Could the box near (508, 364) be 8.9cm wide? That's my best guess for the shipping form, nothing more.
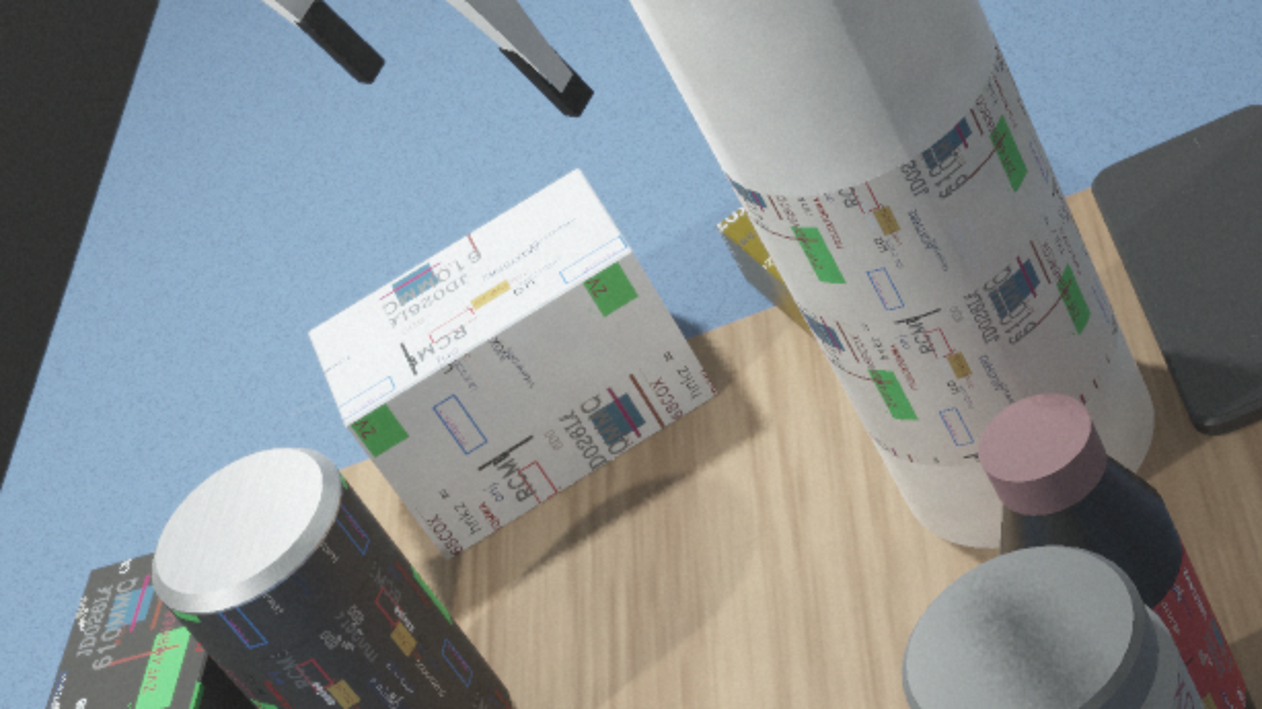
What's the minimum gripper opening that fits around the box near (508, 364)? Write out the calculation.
Distance from the camera ≈ 83.9 cm
Edges: (367, 453), (649, 279)
Apparent size = √((649 − 367)² + (453 − 279)²) = 331 px
Focal length ≈ 2390 px
True size = distance from the camera × apparent size ÷ focal length = 83.9 × 331 ÷ 2390 = 11.6 cm
